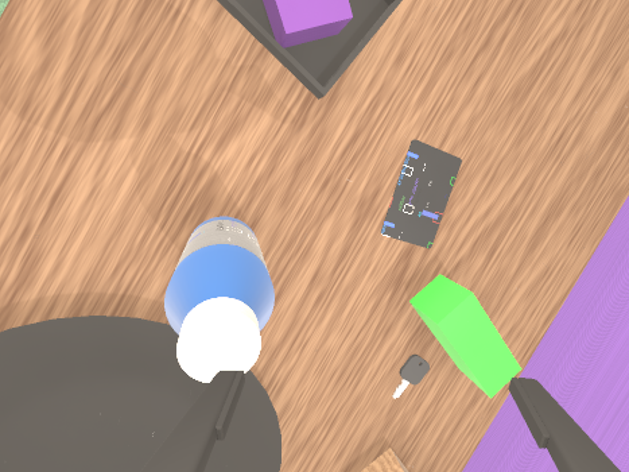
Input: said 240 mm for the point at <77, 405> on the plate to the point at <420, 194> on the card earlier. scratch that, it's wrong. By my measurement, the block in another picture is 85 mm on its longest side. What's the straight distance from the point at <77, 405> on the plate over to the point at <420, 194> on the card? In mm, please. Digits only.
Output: 310
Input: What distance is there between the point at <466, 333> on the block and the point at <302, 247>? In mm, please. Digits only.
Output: 156
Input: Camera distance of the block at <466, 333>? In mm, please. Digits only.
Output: 294
